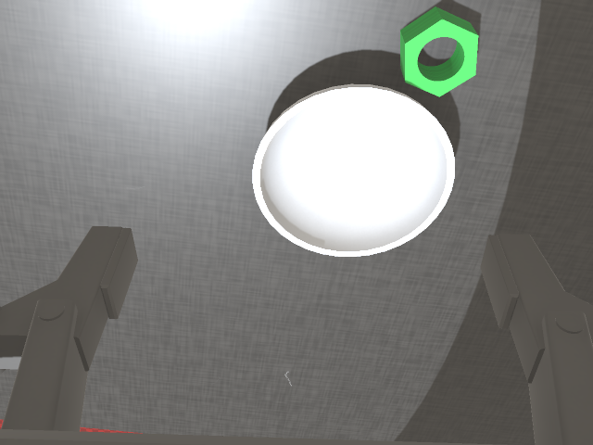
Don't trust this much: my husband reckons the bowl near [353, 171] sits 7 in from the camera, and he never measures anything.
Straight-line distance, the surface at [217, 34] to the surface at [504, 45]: 4 in.
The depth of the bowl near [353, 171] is 10 in.
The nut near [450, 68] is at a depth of 9 in.
